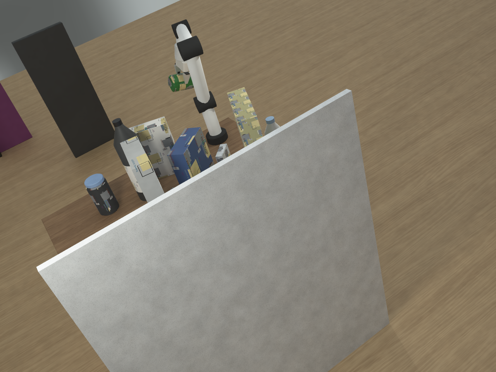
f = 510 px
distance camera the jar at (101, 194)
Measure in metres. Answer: 1.77 m.
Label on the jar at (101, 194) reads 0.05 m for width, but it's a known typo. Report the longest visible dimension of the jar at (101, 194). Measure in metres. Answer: 0.15 m.
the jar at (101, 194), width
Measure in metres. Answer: 0.07 m.
